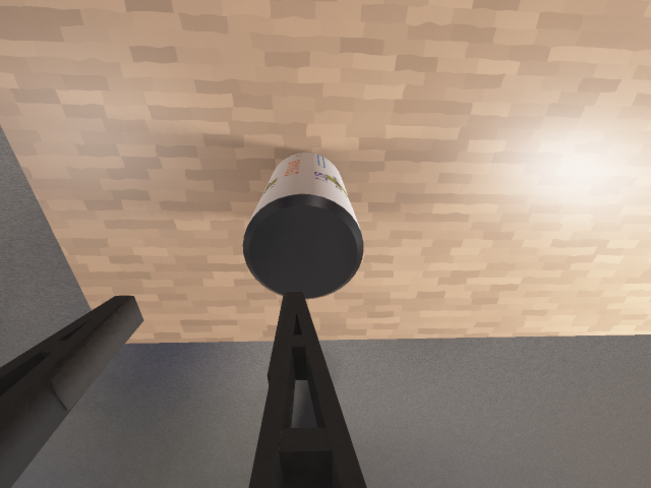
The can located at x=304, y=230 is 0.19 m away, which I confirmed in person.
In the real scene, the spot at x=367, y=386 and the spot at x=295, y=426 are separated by 0.913 m, point to point.
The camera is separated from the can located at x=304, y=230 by 0.19 m.
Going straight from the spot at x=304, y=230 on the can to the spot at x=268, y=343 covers 2.228 m.
